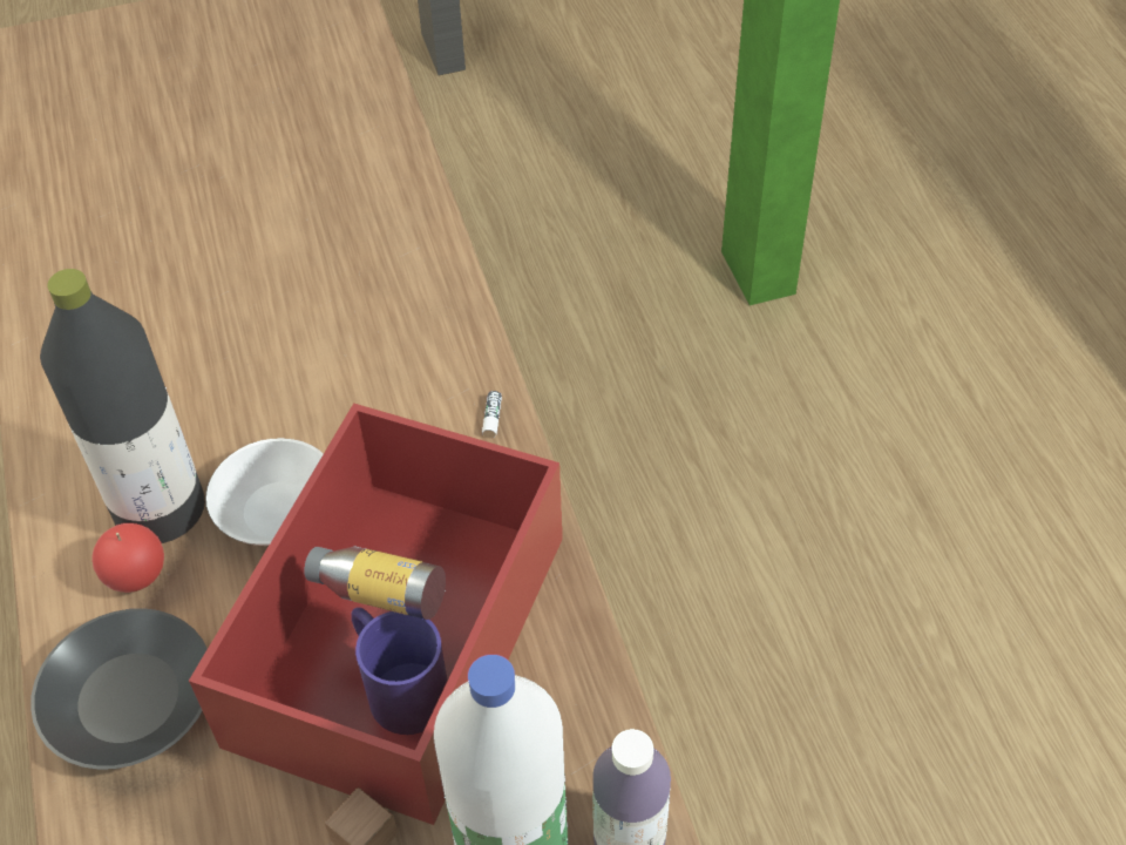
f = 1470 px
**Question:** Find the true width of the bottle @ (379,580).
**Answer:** 1.7 inches

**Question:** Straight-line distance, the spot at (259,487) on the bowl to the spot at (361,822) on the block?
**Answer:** 15 inches

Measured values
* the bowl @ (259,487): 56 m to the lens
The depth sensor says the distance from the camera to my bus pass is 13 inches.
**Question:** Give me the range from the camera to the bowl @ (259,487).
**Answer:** I think there's been a mix-up: it looks like 56 inches, not 56 m.

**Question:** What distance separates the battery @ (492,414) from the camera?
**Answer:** 57.4 inches

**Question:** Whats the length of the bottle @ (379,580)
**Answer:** 4.7 inches

